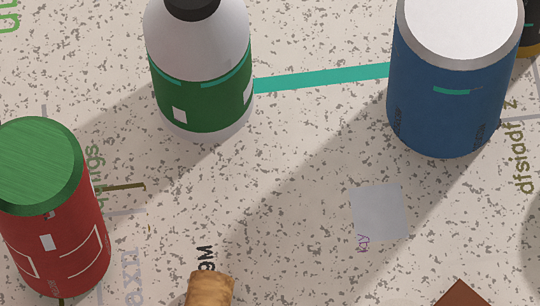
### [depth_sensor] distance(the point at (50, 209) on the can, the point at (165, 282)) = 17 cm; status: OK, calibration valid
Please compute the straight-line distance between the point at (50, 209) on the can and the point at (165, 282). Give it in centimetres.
17 cm

